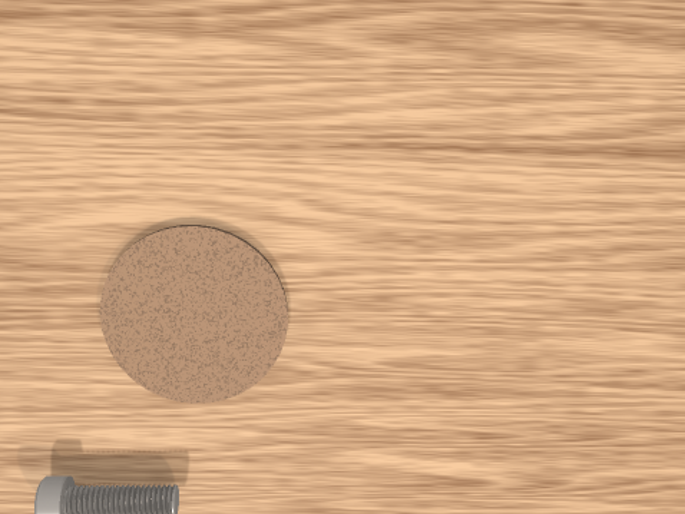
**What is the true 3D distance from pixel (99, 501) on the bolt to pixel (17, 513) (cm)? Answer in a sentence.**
The direct distance between pixel (99, 501) on the bolt and pixel (17, 513) works out to 5 cm.

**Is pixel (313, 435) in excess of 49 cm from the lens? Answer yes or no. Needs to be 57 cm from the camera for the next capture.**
No.

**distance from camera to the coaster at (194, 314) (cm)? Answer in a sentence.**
The coaster at (194, 314) is at a depth of 33 cm.

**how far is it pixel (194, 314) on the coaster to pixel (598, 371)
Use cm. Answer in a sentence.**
Taking depth into account, pixel (194, 314) on the coaster and pixel (598, 371) are 20 cm apart.

